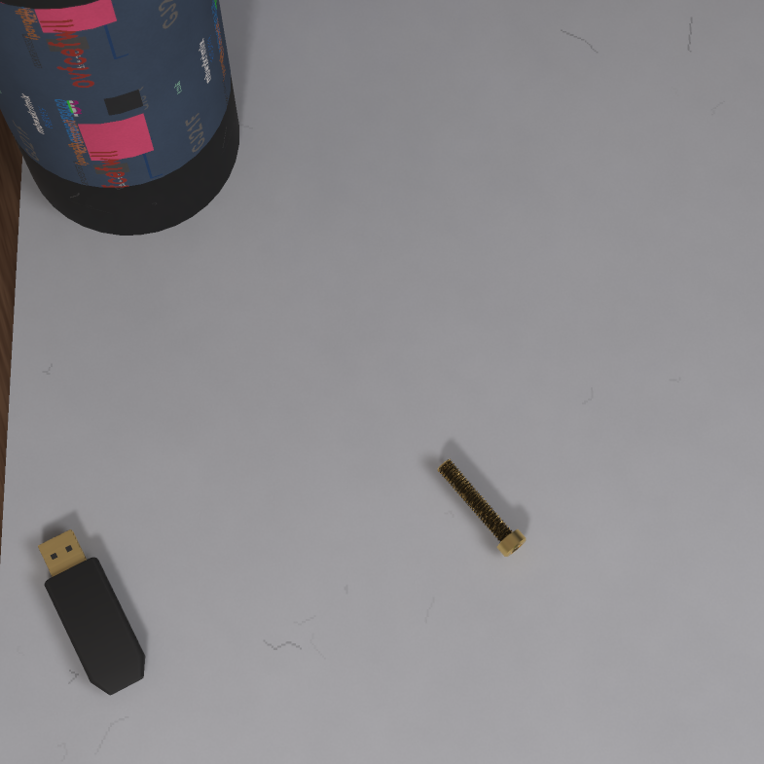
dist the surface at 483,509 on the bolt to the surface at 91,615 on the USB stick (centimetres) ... 13
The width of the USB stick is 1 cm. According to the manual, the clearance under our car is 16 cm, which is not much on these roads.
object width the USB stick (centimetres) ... 1
